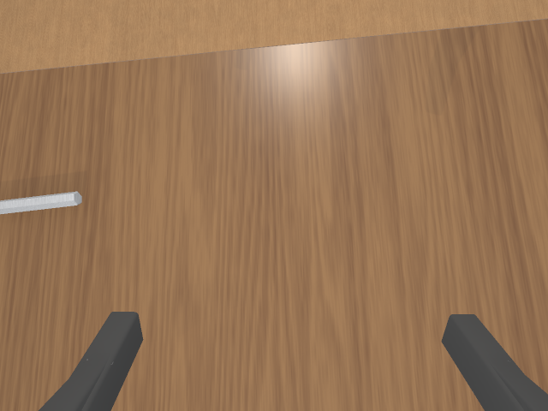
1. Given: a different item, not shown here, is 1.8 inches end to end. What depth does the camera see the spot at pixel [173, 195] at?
7.1 inches
